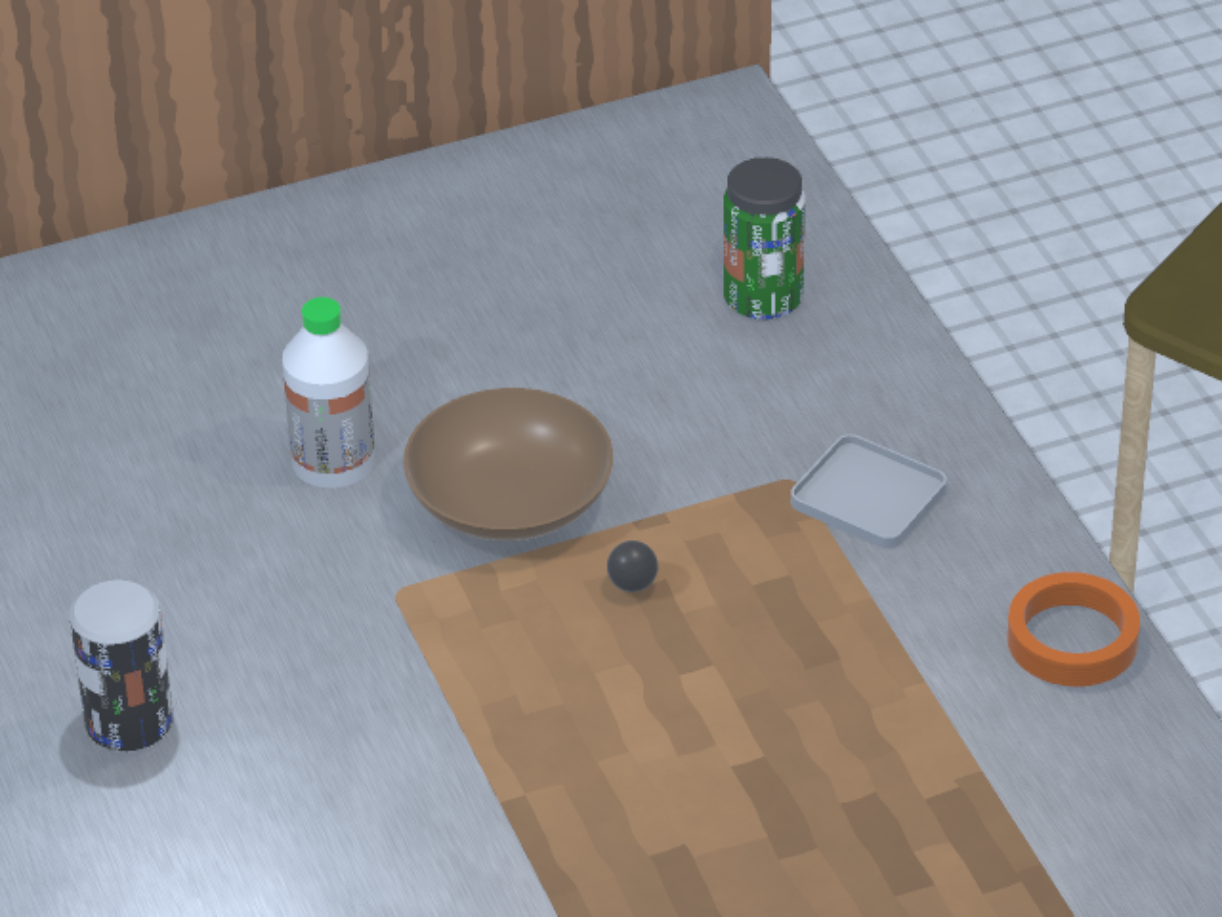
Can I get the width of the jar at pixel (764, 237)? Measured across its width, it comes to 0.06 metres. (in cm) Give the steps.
Physical size ≈ 6.0 cm (from the question)
Answer: 6.0 cm
